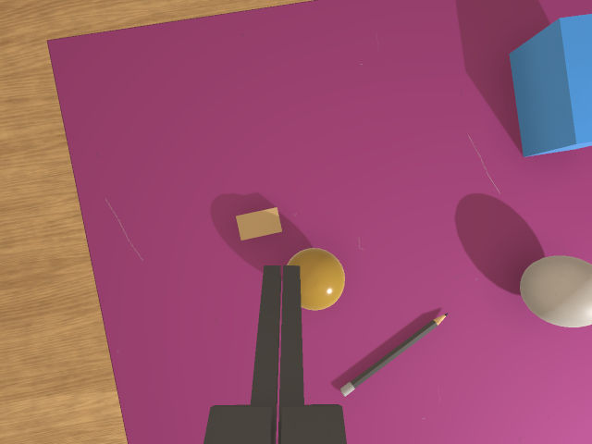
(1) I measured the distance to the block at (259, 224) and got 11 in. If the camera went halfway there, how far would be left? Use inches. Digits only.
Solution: 5.5
